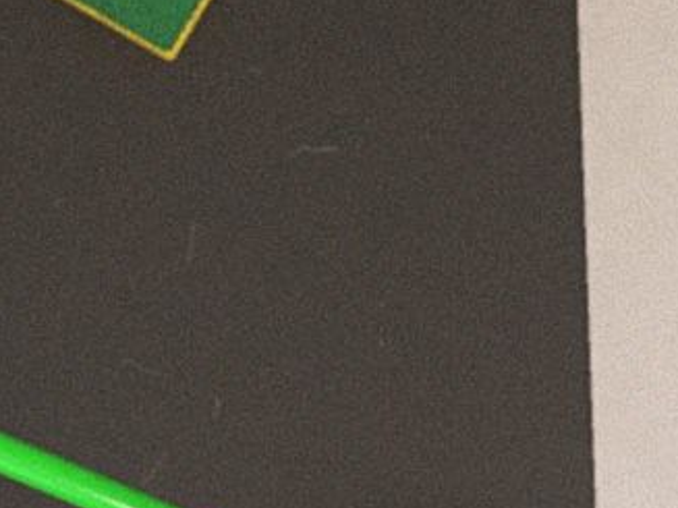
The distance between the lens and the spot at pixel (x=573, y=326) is 101.6 cm.
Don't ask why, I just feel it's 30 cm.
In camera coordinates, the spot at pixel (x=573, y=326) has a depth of 101.6 cm.
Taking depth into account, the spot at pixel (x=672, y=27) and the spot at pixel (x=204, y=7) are 100.6 cm apart.
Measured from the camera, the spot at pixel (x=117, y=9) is 99.8 cm away.
